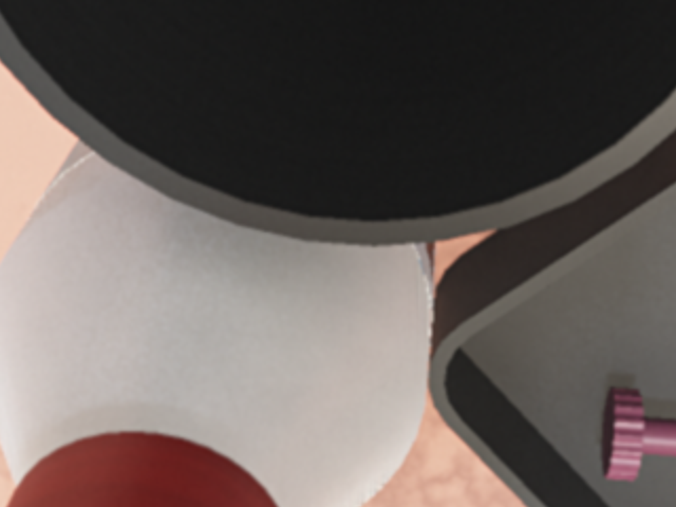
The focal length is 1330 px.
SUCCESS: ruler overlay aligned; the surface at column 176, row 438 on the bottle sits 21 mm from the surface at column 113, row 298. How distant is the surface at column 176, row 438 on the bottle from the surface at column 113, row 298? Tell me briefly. It comes to 21 mm.
